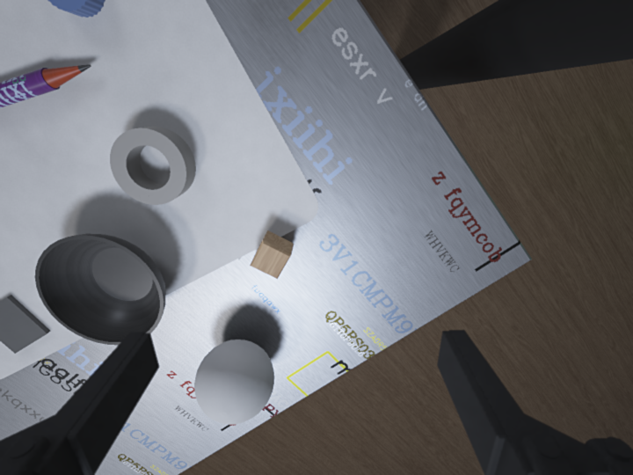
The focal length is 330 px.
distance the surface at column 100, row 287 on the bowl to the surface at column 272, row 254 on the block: 16.8 centimeters
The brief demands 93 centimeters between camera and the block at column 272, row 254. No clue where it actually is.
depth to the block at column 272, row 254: 25.5 centimeters
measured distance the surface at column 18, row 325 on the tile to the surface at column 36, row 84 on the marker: 22.8 centimeters
